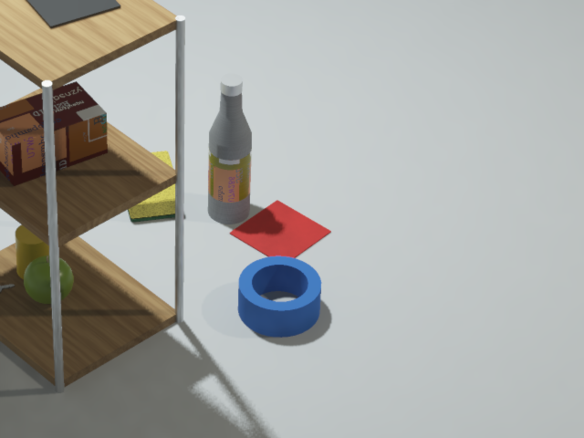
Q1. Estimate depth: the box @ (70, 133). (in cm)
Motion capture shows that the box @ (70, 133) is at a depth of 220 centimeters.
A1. 220 centimeters

